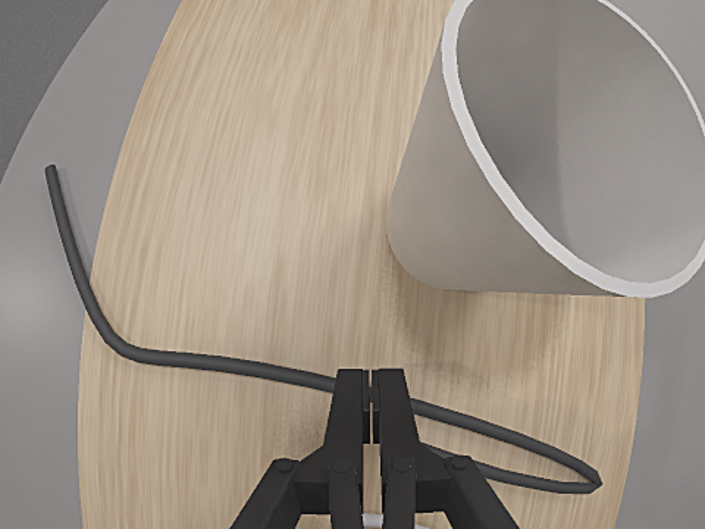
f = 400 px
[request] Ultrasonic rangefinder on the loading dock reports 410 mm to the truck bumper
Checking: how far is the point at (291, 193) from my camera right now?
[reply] around 178 mm
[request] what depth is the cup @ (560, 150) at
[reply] around 136 mm
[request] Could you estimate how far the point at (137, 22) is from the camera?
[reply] around 183 mm
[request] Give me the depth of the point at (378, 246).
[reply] around 179 mm
